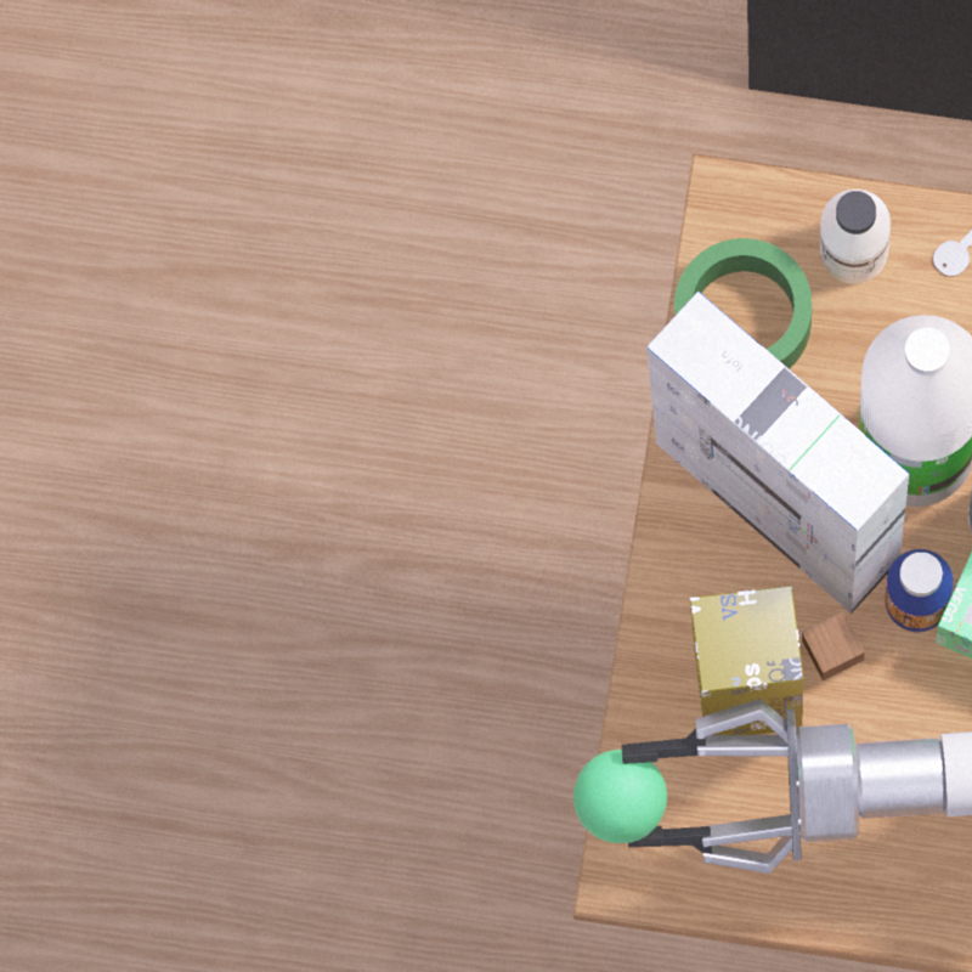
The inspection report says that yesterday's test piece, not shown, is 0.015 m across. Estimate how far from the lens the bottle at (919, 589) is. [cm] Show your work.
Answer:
True size: about 4.8 cm
Opposite edges: (886, 585), (950, 595)
Size in pixels = sqrt((950 - 886)^2 + (595 - 585)^2) = 65 px
Focal length: about 5260 px
Depth = focal length * true size / size in pixels = 5260 * 4.8 / 65 = 388.4 cm
